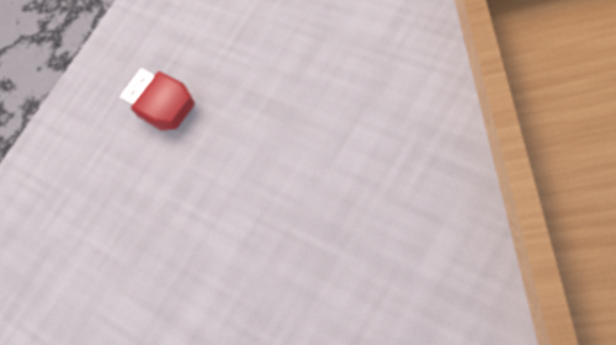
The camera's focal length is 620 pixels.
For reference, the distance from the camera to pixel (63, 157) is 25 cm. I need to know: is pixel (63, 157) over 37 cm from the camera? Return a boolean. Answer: False
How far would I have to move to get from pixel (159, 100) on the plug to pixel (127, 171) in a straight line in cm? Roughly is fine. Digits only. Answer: 3
